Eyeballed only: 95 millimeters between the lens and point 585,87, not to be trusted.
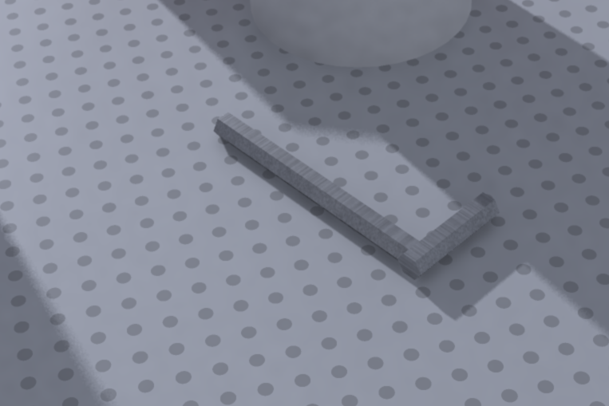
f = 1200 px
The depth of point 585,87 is 374 millimeters.
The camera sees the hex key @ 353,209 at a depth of 329 millimeters.
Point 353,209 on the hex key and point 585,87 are 94 millimeters apart.
